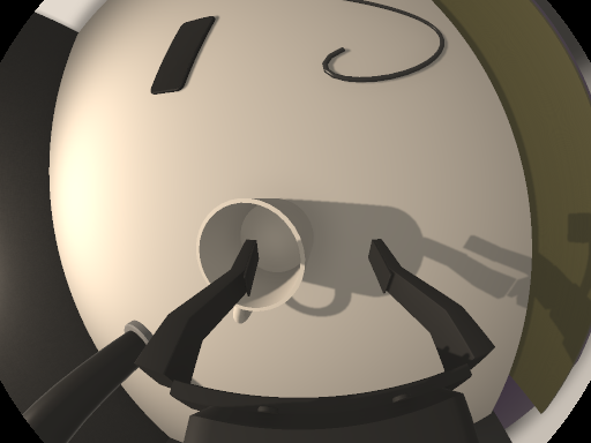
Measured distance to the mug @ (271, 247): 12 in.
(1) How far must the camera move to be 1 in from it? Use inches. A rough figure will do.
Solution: That comes to 11 in.
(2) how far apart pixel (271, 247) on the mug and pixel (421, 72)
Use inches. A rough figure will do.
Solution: Straight line: 15 in.
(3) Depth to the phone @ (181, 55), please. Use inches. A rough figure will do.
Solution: 11 in from the camera.
